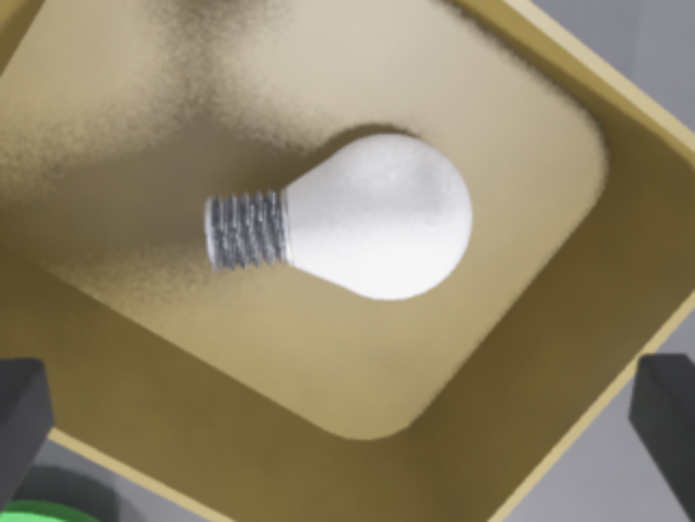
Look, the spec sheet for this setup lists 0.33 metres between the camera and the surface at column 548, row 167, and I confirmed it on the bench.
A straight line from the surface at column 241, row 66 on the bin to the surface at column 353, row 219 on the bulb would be 0.09 metres long.
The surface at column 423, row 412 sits 0.37 metres from the camera.
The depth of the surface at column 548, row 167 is 0.33 metres.
